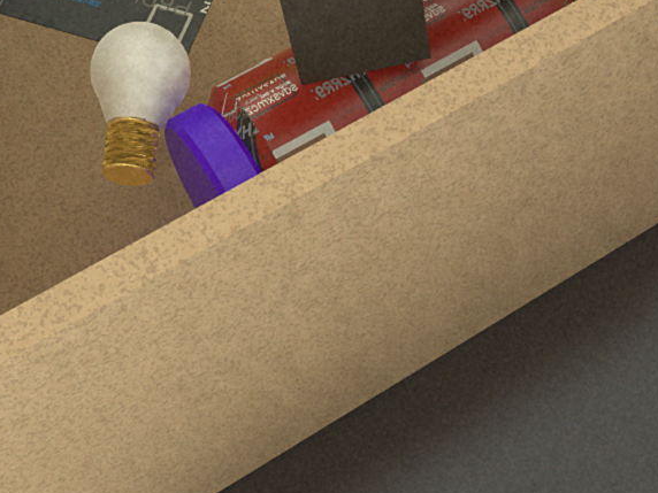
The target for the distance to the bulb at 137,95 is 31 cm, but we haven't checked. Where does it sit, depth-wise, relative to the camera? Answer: 36.6 cm
